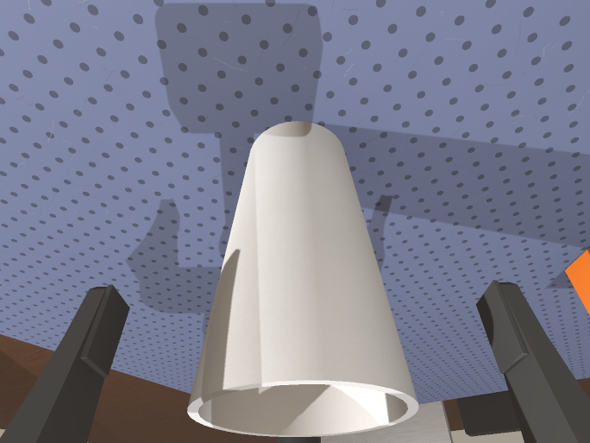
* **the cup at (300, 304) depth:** 97 mm
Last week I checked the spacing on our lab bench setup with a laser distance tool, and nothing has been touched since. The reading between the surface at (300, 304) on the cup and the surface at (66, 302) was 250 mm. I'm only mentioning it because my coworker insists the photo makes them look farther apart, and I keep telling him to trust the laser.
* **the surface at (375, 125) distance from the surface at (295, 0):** 58 mm
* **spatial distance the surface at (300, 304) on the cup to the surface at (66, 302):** 250 mm
